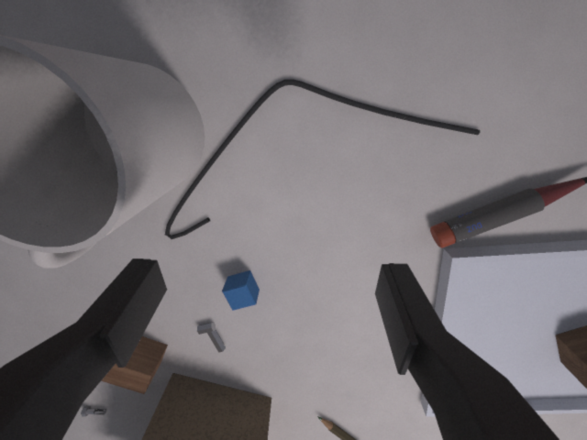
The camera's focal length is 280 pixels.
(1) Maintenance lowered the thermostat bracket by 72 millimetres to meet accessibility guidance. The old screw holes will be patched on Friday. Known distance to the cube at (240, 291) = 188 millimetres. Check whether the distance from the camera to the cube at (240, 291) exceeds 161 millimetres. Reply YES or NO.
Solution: YES
